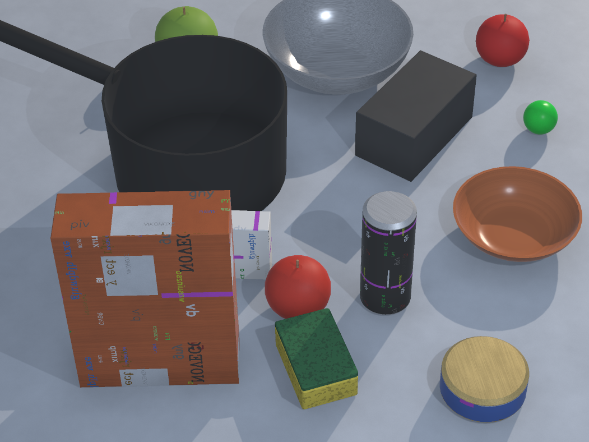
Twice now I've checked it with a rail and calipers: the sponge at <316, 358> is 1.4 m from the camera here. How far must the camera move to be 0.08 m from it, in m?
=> 1.32
